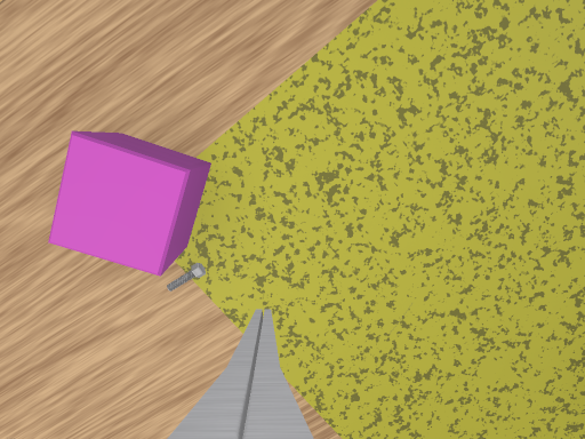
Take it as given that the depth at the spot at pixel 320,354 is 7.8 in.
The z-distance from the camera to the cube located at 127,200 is 5.3 in.
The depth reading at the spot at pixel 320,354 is 7.8 in.
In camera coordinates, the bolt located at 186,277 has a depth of 7.2 in.
